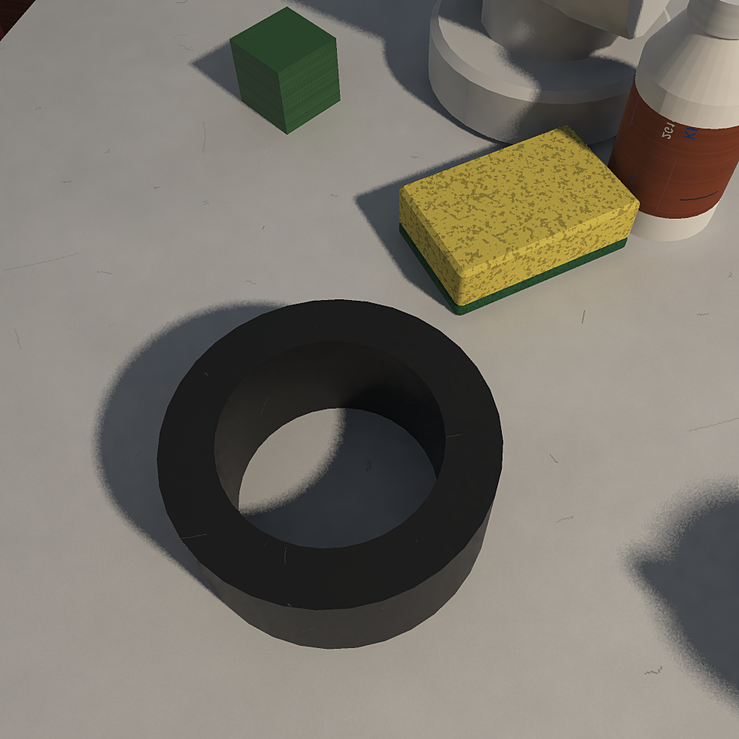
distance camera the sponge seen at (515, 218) 335 mm
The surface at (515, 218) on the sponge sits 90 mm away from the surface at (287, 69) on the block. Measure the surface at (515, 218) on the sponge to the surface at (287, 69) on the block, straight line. 90 mm
